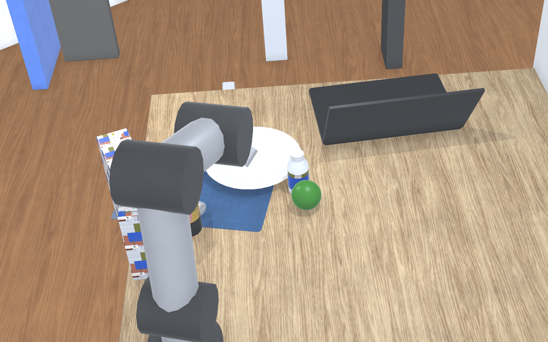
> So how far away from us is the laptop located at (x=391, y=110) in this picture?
around 1.85 m
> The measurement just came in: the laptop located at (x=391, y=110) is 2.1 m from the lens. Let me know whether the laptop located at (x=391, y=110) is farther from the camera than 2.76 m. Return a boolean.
false
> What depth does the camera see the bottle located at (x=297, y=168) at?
around 2.07 m
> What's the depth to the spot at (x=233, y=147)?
around 1.63 m
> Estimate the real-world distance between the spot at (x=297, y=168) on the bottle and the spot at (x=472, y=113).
around 0.59 m
